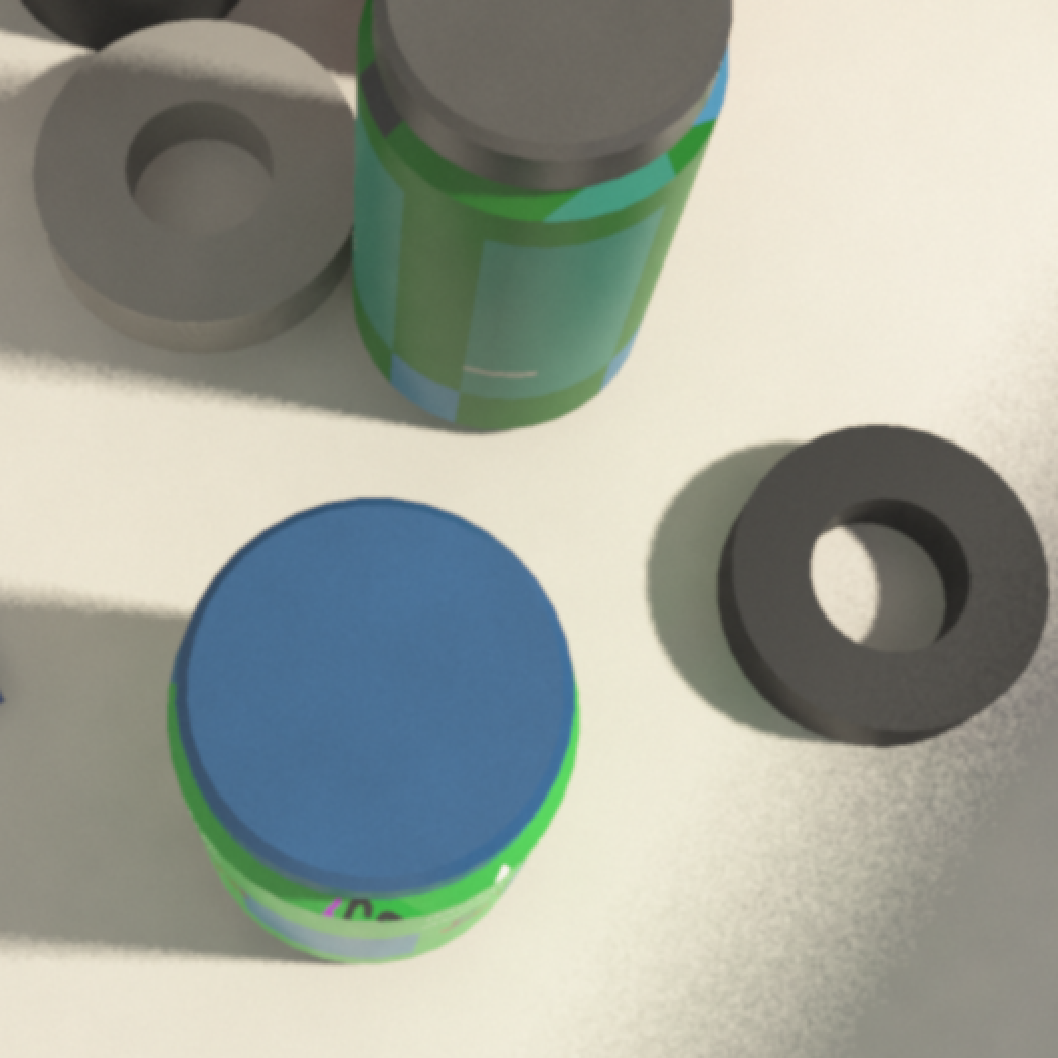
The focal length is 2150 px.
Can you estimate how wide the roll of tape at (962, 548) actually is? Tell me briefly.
2.6 in wide.

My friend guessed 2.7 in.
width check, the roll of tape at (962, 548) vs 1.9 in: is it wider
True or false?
true

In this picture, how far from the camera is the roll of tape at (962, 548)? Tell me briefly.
Somewhere near 17.1 in.

